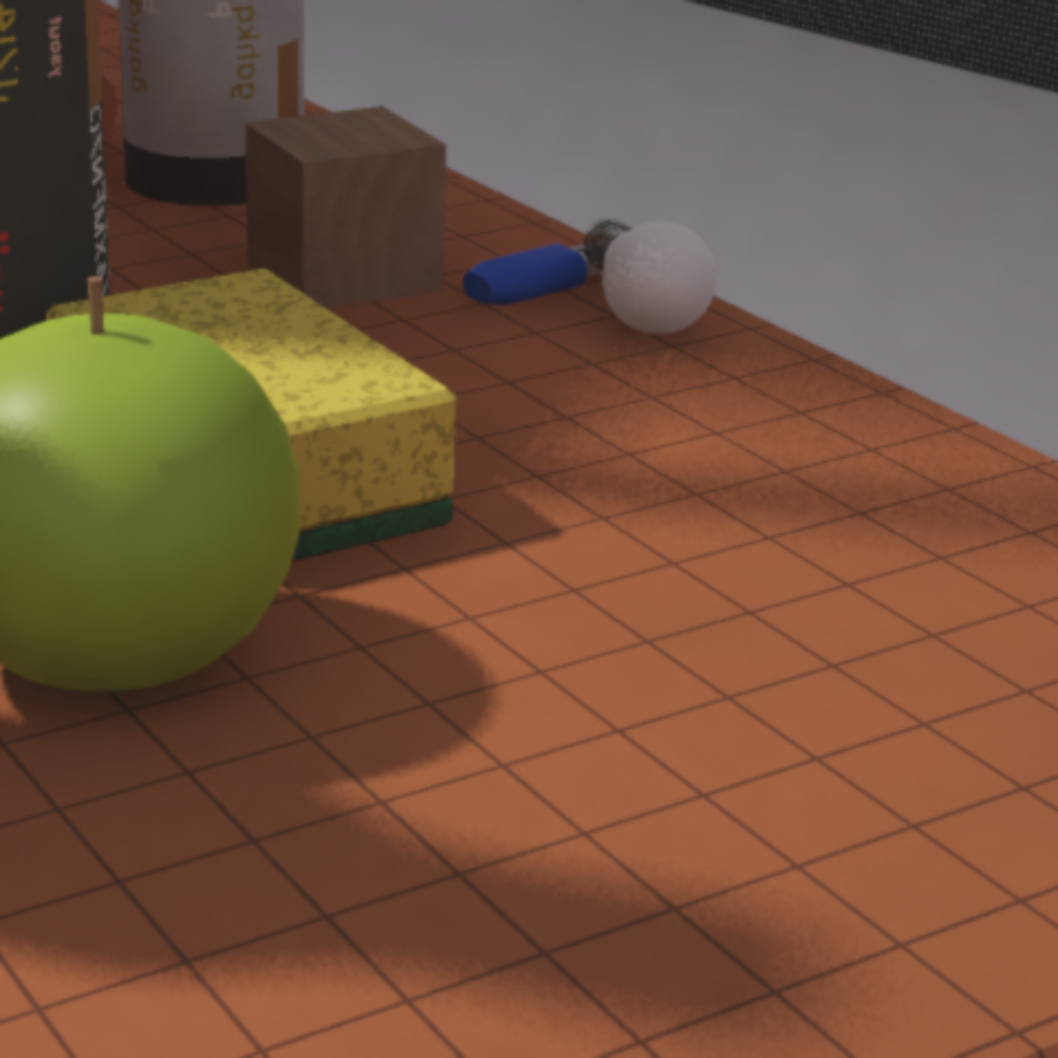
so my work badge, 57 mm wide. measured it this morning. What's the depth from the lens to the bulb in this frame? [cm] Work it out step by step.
Actual size: about 2.8 cm
Edge pixels: (602, 274), (714, 282)
Apparent size = sqrt((714 - 602)^2 + (282 - 274)^2) = 112 px
Focal length: about 2350 px
Distance from the camera = focal length * actual size / apparent size = 2350 * 2.8 / 112 = 58.8 cm
